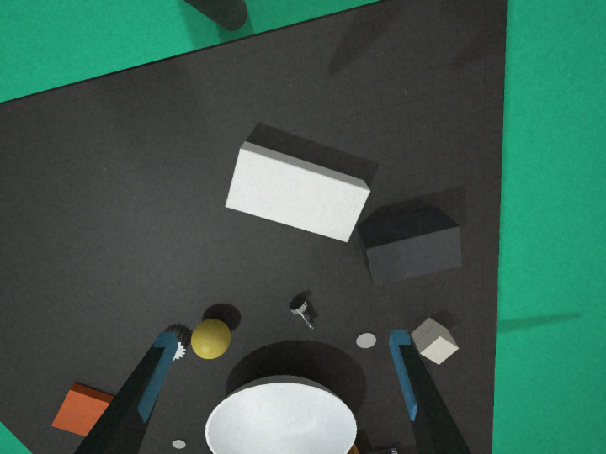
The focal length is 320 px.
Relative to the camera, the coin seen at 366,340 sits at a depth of 37.1cm.
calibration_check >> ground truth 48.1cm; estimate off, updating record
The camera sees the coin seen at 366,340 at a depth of 48.1cm.
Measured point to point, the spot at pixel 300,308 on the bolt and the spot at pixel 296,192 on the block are 16.6cm apart.
